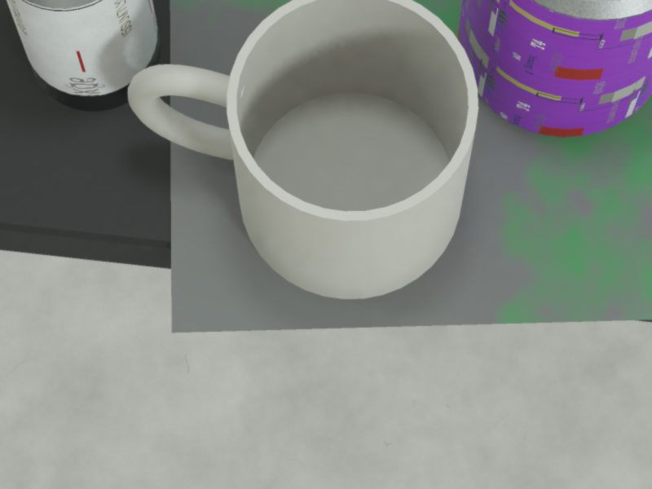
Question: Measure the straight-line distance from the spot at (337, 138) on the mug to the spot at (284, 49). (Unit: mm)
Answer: around 60mm

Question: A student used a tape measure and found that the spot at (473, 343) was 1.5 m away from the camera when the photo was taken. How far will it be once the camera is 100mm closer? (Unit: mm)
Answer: 1400mm

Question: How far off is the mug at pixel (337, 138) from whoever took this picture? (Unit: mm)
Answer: around 691mm

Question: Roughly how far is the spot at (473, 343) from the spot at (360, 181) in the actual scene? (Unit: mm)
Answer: around 825mm

